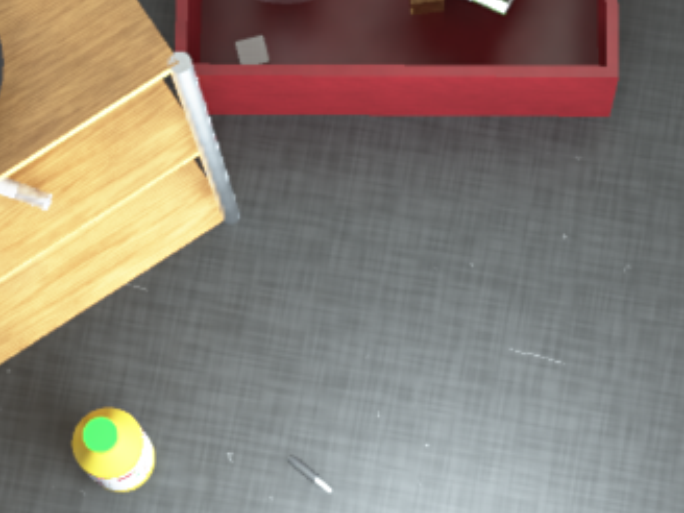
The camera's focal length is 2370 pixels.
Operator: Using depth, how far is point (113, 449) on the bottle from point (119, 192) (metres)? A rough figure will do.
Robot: around 0.2 m
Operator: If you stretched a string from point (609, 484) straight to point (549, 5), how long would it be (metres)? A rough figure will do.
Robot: around 0.5 m
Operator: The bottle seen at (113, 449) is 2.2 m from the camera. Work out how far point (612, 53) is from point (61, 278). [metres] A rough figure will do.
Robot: around 0.6 m
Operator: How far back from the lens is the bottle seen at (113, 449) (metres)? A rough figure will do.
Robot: 2.2 m
